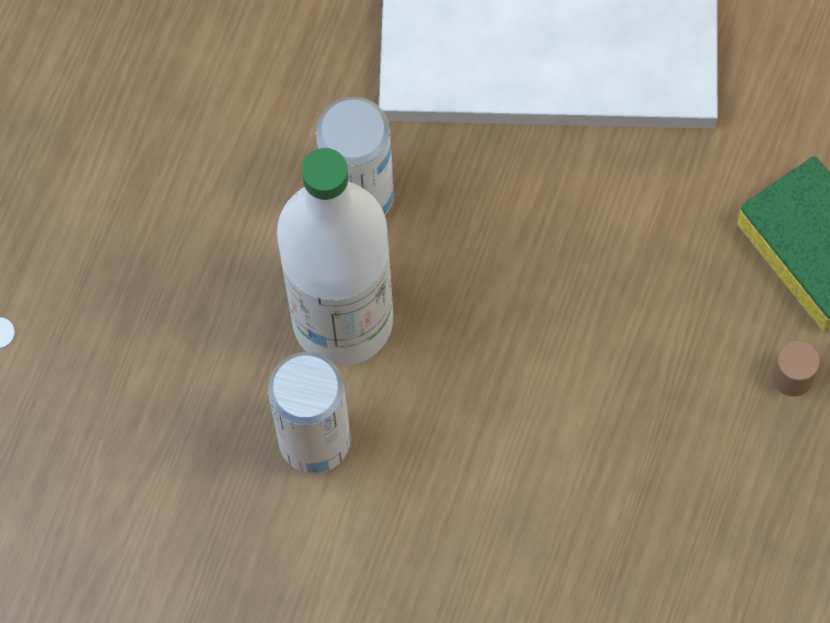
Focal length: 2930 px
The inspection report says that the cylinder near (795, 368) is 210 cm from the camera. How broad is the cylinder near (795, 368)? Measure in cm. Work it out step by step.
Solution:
Distance = 210.0 cm, as given
Edges: (776, 361), (815, 374)
Apparent size = sqrt((815 - 776)^2 + (374 - 361)^2) = 41 px
True size = distance * apparent size / focal length = 210.0 * 41 / 2930 = 2.9 cm
